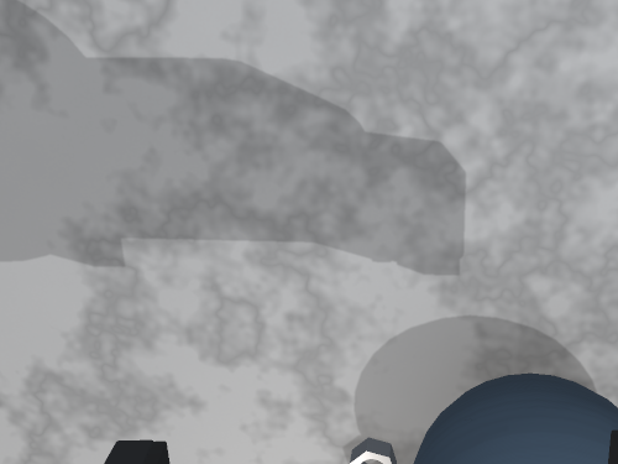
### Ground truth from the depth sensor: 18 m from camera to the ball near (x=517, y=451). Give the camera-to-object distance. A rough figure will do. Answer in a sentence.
I think there's been a mix-up: it looks like 18cm, not 18 m.

